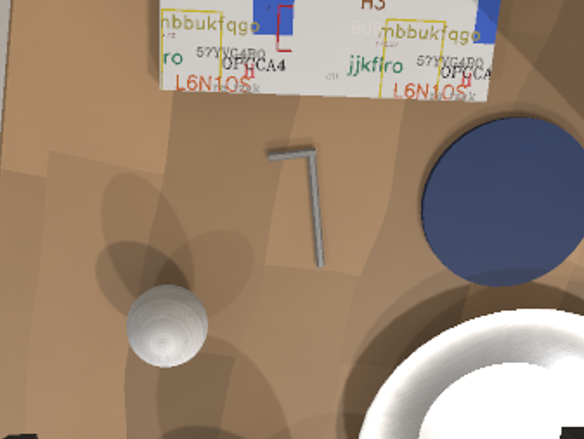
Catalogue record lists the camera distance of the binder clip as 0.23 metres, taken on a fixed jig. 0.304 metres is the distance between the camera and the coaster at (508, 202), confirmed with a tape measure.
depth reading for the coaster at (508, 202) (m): 0.304
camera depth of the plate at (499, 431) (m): 0.344
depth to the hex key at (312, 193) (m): 0.294
